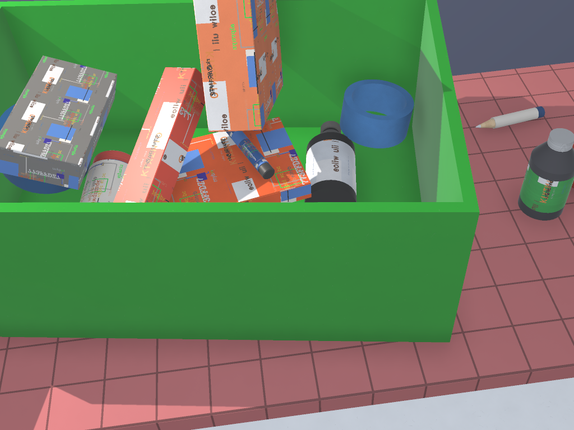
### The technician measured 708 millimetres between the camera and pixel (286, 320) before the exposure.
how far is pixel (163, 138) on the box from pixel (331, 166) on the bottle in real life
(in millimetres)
229

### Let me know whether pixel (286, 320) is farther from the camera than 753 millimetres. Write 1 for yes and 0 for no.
0

